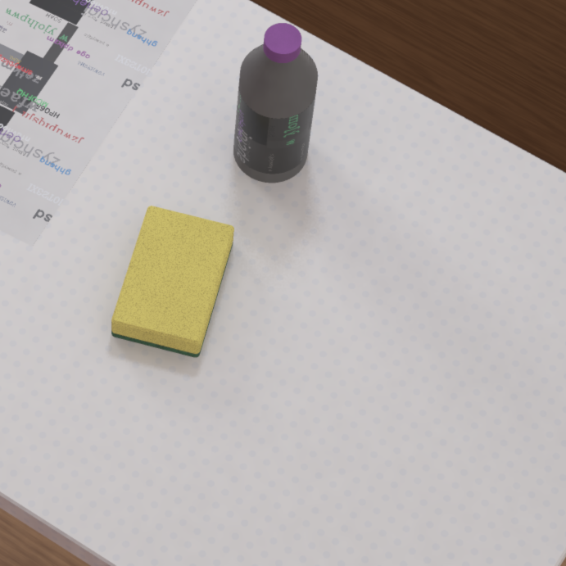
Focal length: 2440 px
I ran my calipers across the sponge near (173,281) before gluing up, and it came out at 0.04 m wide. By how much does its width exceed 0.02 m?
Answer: It works out to 0.02 m.
